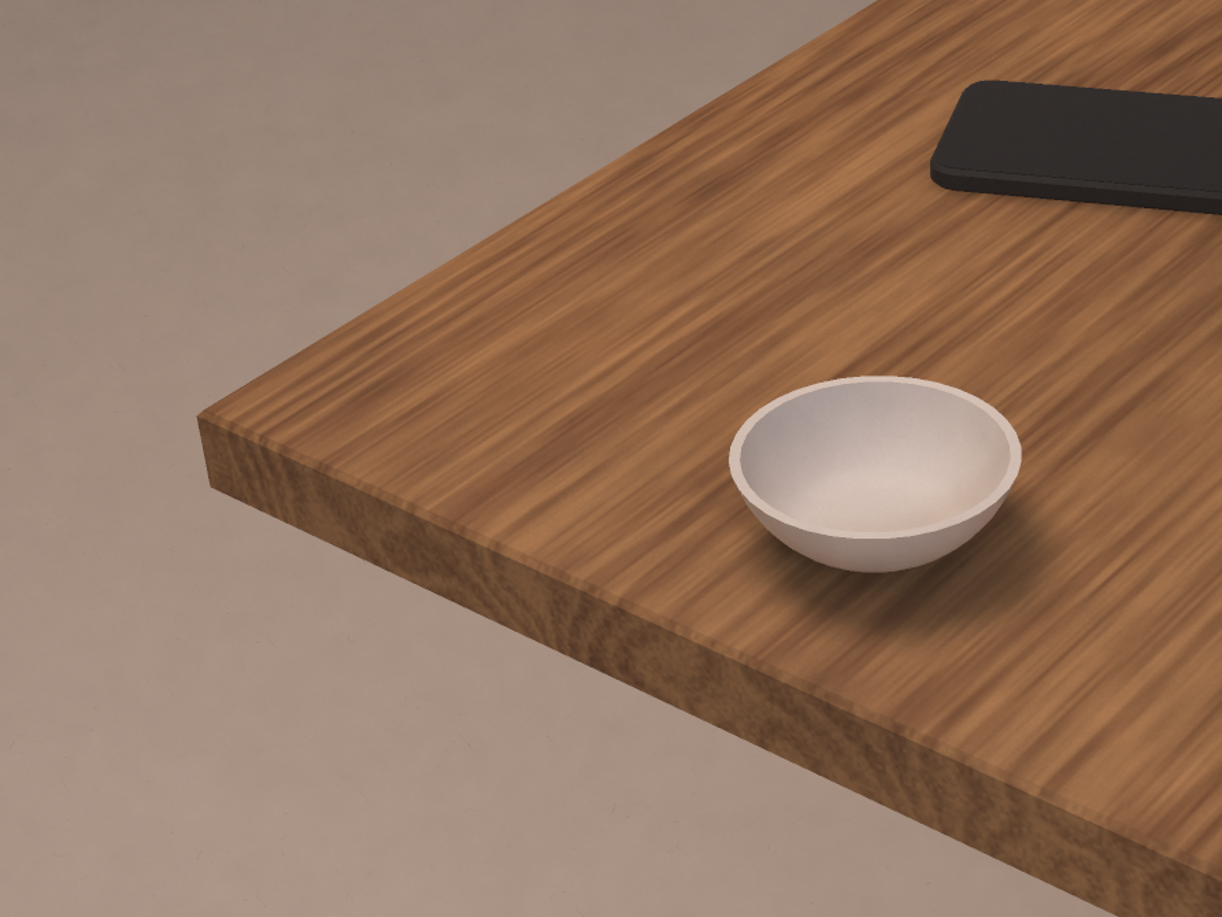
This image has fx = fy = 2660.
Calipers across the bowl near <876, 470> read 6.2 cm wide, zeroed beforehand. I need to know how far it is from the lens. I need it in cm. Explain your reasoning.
Actual size = 6.2 cm (from the question)
Edges: (732, 474), (1017, 474)
Size in pixels = 1017 − 732 = 285 px
Depth = focal length × actual size / size in pixels = 2660 × 6.2 / 285 = 57.9 cm
